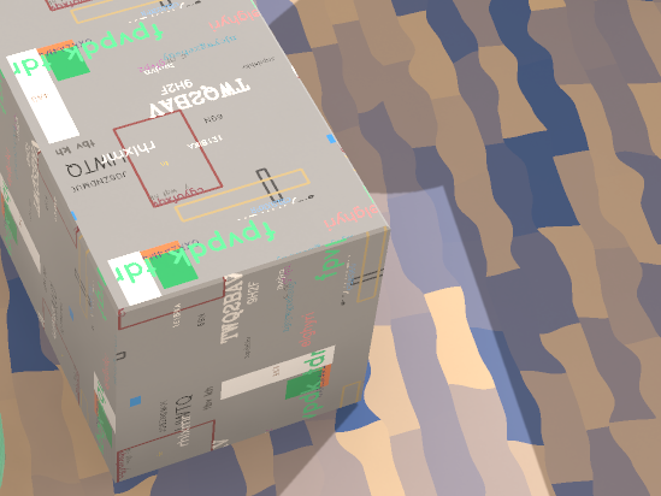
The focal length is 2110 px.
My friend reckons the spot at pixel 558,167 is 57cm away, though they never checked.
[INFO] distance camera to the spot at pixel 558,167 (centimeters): 61
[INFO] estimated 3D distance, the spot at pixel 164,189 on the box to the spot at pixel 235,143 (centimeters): 2
